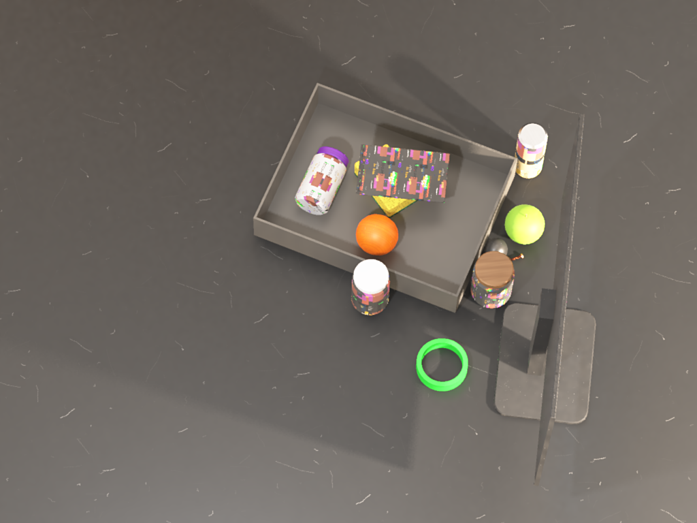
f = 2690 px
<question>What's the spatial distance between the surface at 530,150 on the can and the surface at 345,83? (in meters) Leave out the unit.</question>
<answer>0.41</answer>
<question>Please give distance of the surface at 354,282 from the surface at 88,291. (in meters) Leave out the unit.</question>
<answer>0.49</answer>
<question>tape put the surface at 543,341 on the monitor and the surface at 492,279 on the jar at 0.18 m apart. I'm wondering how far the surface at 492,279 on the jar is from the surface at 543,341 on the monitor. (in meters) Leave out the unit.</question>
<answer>0.18</answer>
